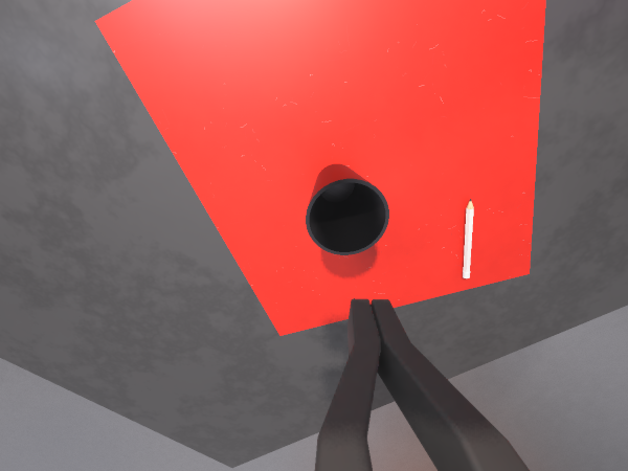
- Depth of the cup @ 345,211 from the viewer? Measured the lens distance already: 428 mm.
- The stated value is 428 mm.
